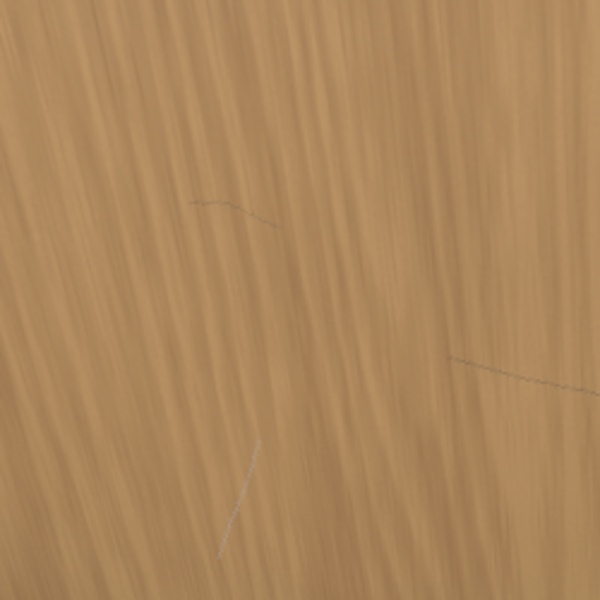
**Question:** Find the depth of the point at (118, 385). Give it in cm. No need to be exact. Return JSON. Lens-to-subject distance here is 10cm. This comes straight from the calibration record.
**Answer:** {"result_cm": 10}

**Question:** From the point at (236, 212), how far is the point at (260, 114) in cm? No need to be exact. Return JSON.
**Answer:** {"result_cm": 1}

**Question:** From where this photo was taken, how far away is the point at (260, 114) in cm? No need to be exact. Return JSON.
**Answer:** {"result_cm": 9}

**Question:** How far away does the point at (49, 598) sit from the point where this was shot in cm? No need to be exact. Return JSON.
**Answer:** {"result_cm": 11}

